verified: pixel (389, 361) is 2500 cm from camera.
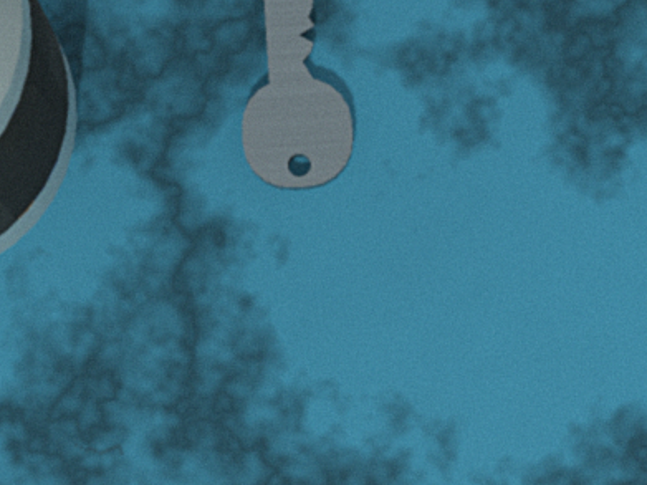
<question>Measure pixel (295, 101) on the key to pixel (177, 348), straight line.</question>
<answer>4.7 cm</answer>
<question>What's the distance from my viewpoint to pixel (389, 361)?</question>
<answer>It looks closer to 63 cm, so I'd double-check that 2500 cm.</answer>
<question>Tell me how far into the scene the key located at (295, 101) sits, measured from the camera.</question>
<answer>63.3 cm</answer>
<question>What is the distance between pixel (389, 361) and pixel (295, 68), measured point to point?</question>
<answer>5.3 cm</answer>
